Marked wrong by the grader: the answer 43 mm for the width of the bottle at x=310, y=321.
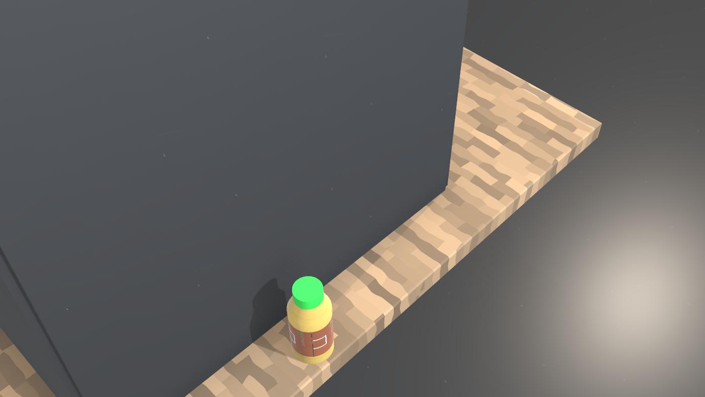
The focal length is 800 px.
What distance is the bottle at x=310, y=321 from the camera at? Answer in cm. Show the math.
True size ≈ 4.3 cm
Edges: (288, 322), (332, 318)
Size in the image = sqrt((332 - 288)^2 + (322 - 318)^2) = 44 px
Distance from the camera = focal length * true size / size in the image = 800 * 4.3 / 44 = 78.2 cm
